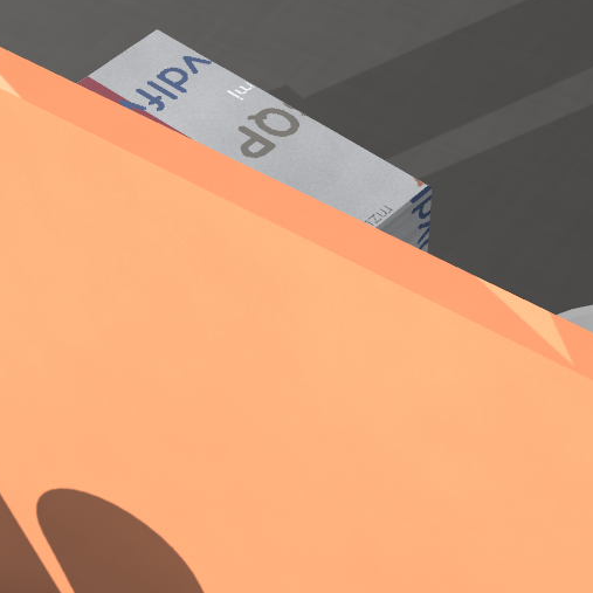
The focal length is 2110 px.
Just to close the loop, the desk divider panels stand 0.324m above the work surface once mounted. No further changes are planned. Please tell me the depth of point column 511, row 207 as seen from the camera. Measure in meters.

0.761m.

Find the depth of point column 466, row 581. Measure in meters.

0.474m.

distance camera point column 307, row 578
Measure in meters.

0.515m.

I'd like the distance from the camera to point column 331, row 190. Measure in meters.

0.537m.

